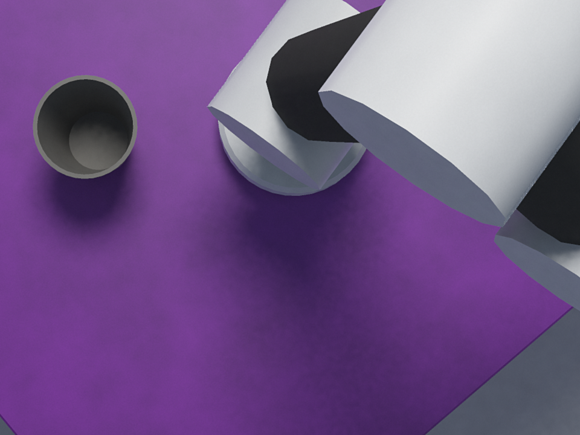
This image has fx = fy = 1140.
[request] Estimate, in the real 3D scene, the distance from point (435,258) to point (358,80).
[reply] 497mm
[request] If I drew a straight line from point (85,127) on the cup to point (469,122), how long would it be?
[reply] 536mm
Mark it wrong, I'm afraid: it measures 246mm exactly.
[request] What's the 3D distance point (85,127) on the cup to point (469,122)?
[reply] 246mm
